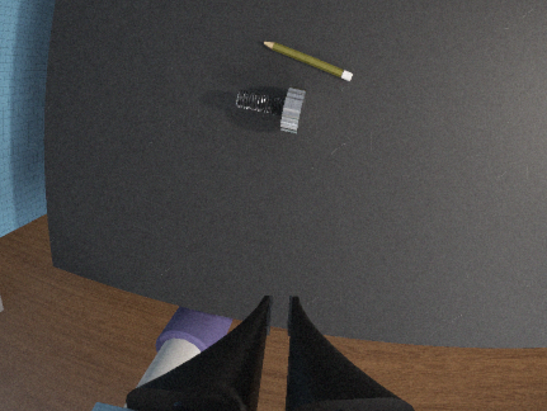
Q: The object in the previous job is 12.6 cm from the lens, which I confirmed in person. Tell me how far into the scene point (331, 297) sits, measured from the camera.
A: approx. 46.7 cm
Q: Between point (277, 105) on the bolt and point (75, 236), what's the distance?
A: approx. 36.1 cm
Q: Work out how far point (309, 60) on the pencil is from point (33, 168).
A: approx. 61.6 cm
